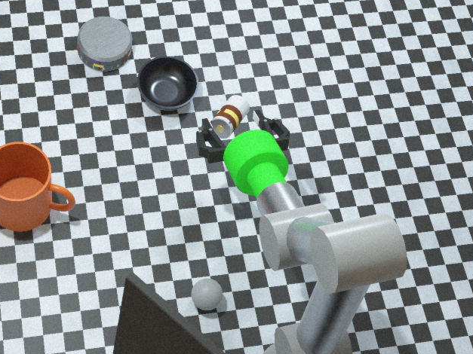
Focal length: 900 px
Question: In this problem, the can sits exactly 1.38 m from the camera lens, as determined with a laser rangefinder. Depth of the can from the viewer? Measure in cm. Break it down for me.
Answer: Distance ≈ 138.0 cm, as given
So the depth is 138.0 cm.
